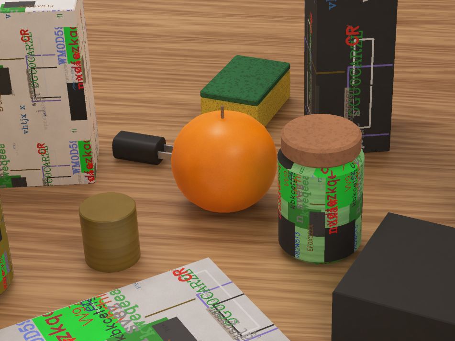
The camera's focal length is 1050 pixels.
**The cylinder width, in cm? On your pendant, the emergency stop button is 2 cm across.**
4

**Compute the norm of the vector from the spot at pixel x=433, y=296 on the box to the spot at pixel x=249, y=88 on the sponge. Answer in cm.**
34.8

